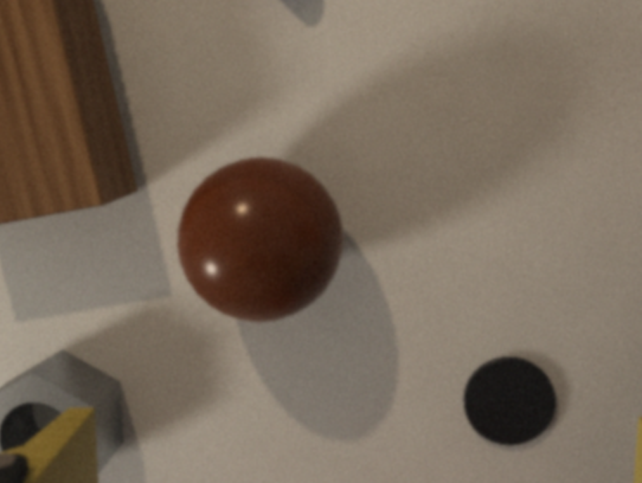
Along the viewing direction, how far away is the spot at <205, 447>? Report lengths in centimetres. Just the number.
21.4
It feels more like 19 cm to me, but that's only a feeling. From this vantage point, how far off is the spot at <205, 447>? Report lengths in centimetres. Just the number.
21.4
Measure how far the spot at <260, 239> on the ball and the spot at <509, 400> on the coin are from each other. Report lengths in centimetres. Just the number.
8.7
